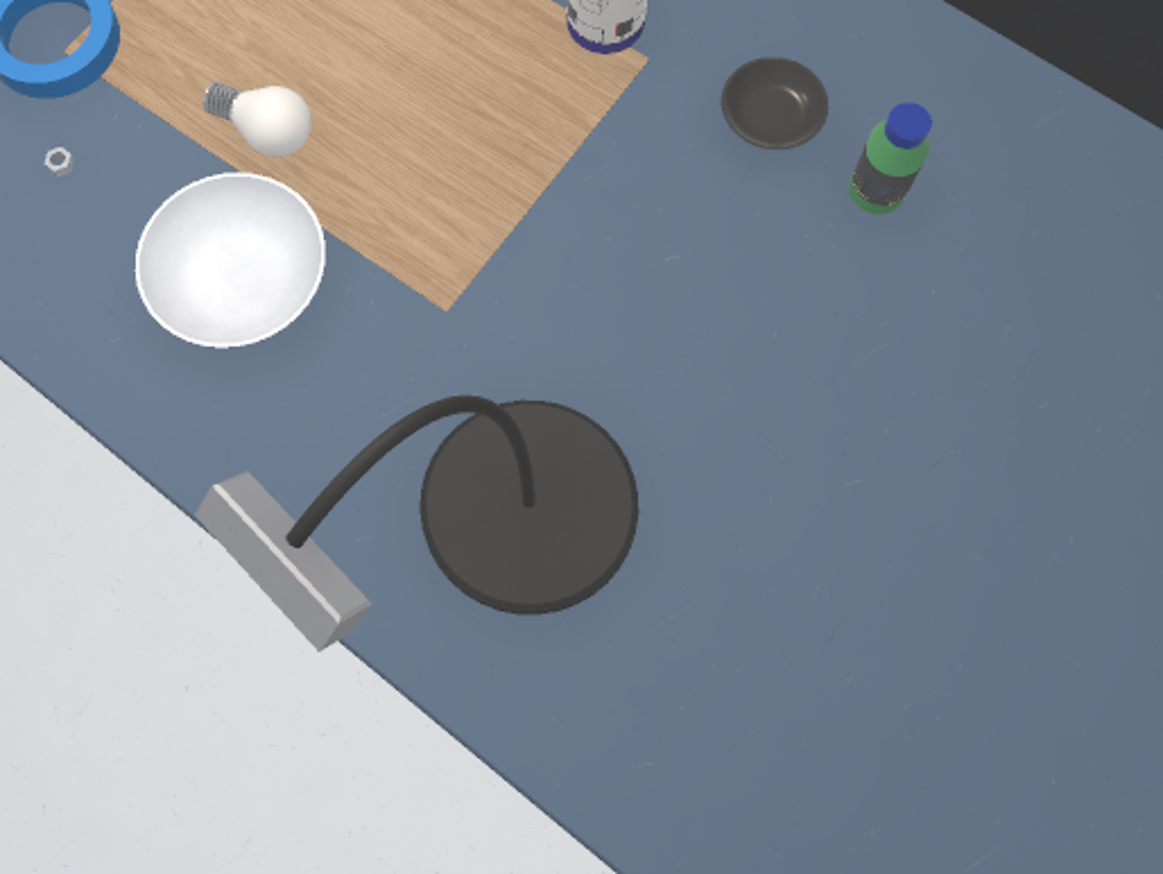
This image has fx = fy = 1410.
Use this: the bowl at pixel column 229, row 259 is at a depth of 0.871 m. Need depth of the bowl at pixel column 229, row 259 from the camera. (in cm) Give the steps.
Depth = 87.1 cm (your figure)
There's nothing to calculate: the depth is 87.1 cm.
